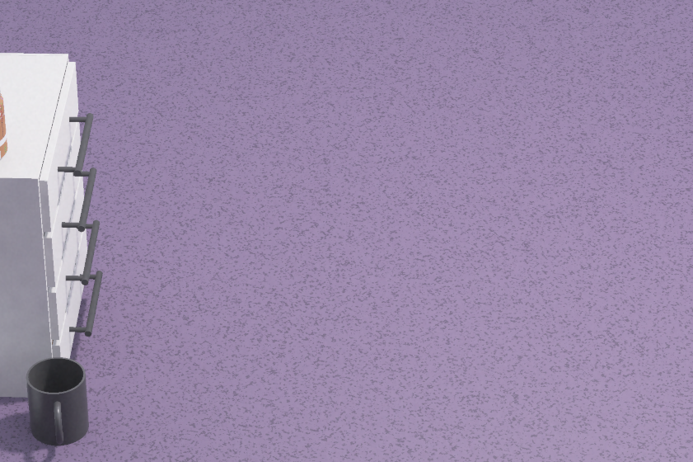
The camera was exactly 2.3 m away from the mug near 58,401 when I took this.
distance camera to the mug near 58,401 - 2.3 m
